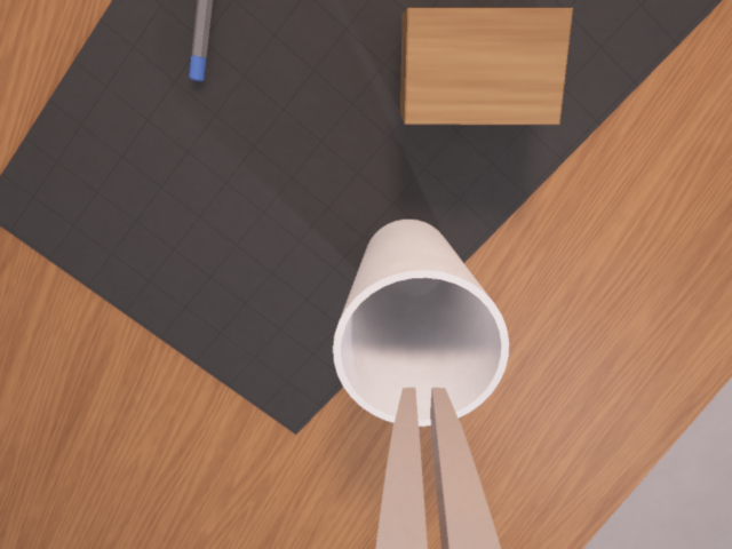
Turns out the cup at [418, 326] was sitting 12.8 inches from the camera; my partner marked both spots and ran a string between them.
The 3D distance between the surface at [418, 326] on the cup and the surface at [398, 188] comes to 3.1 inches.
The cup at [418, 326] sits 12.8 inches from the camera.
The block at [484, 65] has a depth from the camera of 10.2 inches.
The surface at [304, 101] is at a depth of 12.6 inches.
